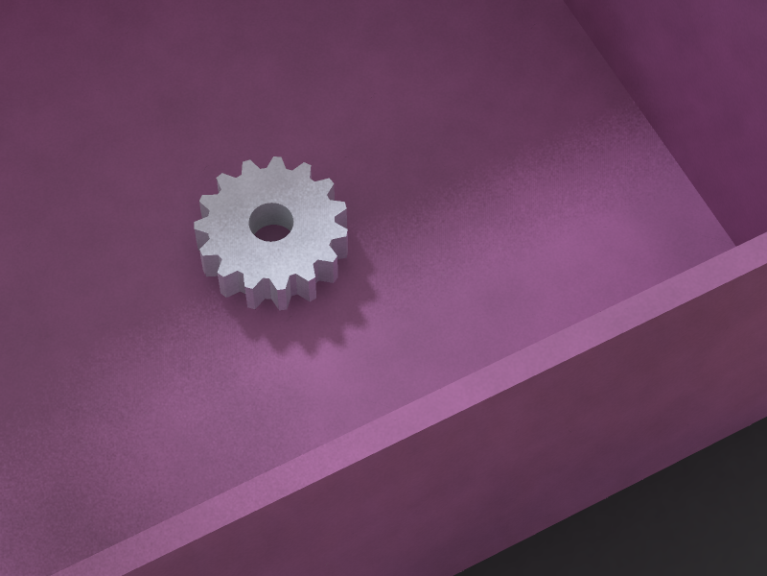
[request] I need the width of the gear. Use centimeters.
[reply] 4.7
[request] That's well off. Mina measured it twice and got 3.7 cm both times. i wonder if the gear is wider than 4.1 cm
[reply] no
